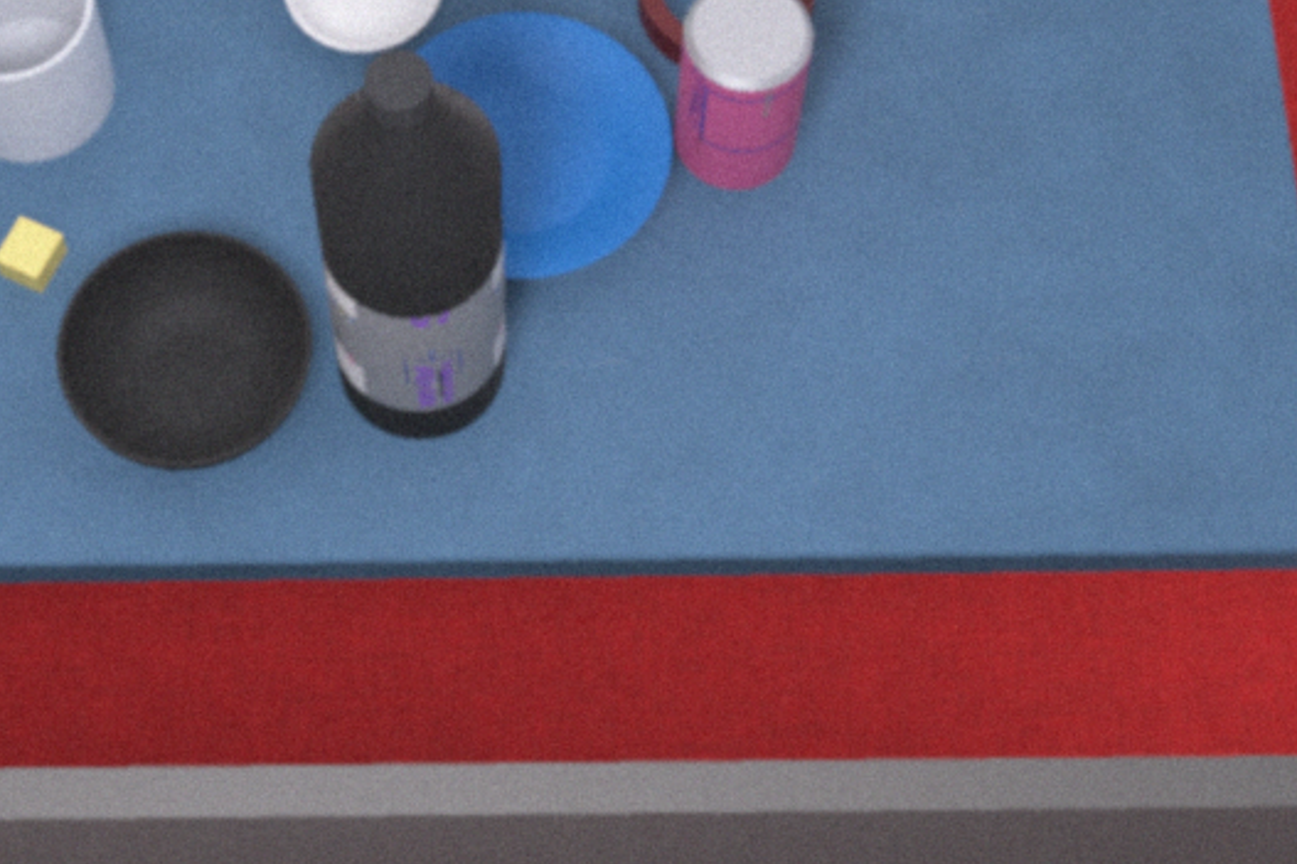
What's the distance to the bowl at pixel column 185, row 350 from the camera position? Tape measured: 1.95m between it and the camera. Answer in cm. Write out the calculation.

Depth ≈ 195.0 cm (your figure)
No estimate is needed, so the answer is 195.0 cm.
